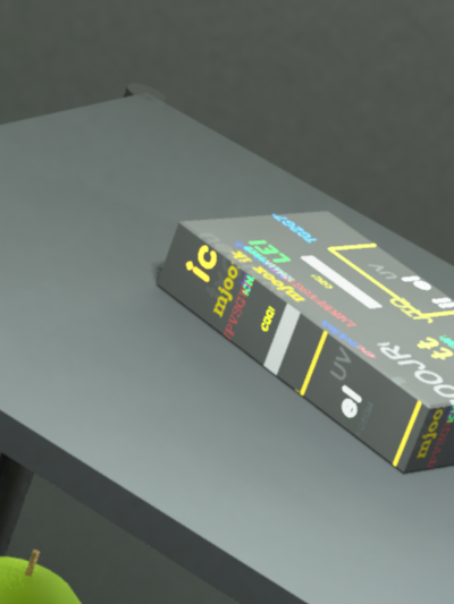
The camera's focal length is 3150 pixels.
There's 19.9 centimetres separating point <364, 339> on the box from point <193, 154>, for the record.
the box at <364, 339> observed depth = 105 centimetres.
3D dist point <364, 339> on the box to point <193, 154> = 19.9 centimetres.
